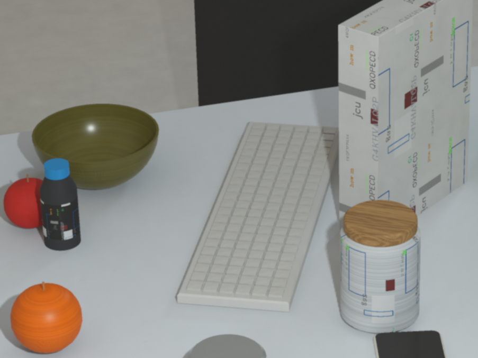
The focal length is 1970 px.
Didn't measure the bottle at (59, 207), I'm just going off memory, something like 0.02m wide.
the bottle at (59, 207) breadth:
0.04m
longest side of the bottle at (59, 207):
0.11m
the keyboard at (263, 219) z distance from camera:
2.4m
